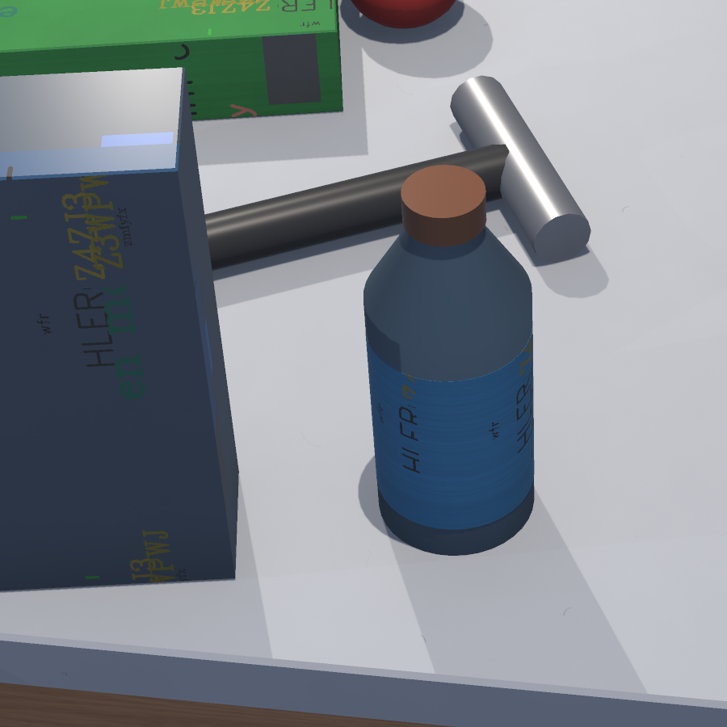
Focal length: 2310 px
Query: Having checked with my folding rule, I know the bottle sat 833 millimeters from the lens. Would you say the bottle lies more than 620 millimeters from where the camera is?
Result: yes
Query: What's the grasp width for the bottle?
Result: 61 millimeters
